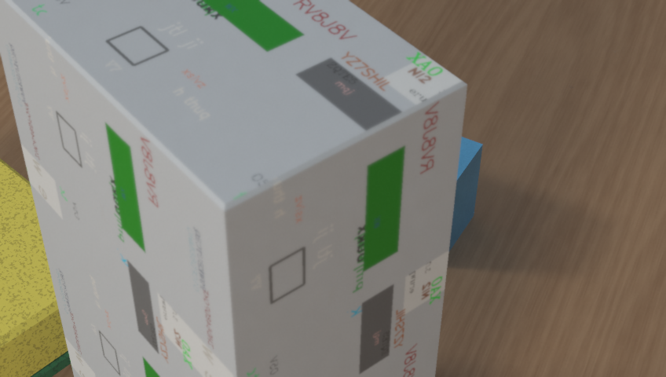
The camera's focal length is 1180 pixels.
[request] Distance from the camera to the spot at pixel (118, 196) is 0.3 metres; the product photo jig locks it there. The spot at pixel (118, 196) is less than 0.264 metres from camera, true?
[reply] no
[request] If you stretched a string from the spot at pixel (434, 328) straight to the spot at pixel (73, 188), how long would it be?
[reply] around 0.11 metres
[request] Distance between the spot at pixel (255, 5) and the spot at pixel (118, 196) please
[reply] around 0.06 metres
